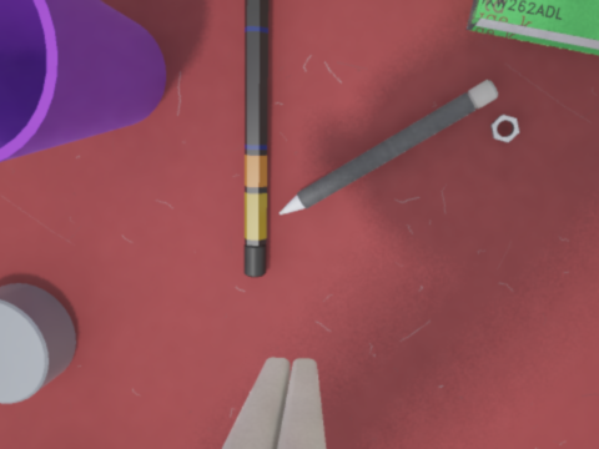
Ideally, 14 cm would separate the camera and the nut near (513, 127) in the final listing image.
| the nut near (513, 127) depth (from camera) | 20.9 cm |
